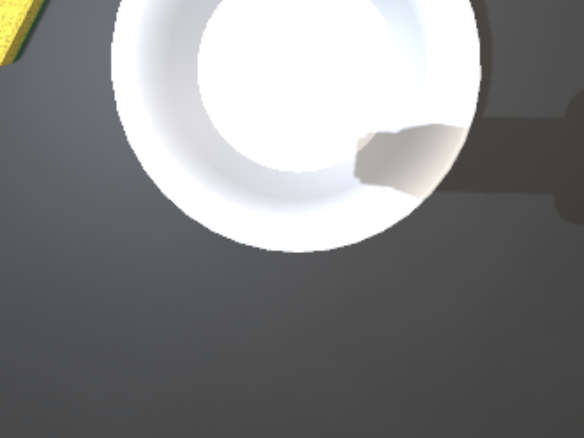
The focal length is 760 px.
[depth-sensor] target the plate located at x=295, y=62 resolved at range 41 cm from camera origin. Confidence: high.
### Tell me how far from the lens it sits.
41 cm

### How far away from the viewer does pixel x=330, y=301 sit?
45 cm

